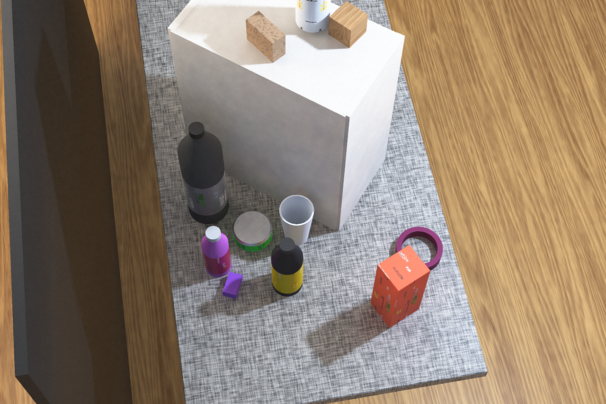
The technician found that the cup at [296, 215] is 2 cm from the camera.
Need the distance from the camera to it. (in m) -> 2 cm can't be right. It looks like about 2.05 m.
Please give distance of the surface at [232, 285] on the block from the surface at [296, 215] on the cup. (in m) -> ~0.2 m
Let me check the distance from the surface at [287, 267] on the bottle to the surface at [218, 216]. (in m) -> ~0.25 m
